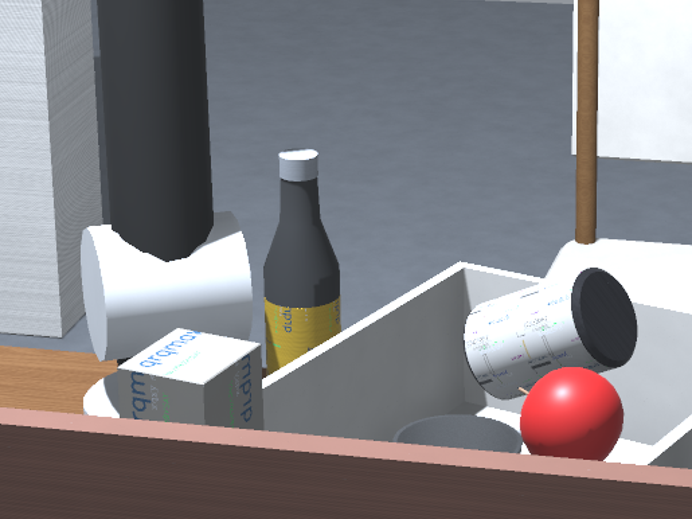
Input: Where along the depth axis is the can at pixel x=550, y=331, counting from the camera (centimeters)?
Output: 174
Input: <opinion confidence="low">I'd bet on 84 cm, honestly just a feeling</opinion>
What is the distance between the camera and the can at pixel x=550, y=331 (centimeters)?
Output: 174
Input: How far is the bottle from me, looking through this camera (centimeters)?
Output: 190
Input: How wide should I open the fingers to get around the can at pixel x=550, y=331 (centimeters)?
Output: 6
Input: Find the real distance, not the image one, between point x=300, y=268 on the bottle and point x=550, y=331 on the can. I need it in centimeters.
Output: 24
